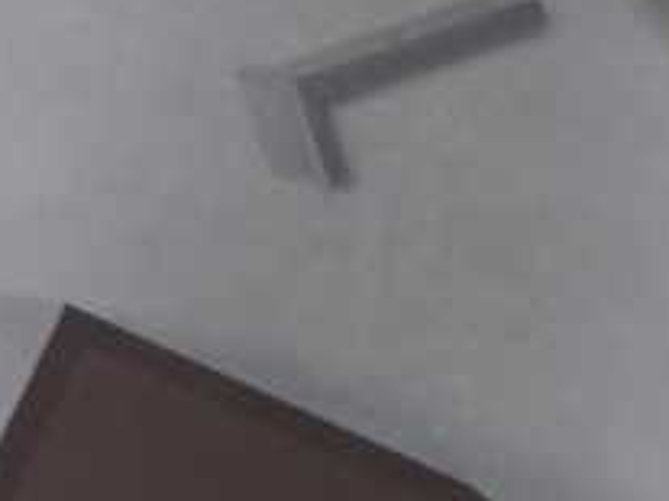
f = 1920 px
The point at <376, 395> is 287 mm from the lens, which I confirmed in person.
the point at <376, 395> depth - 287 mm
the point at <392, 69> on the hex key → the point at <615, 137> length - 37 mm
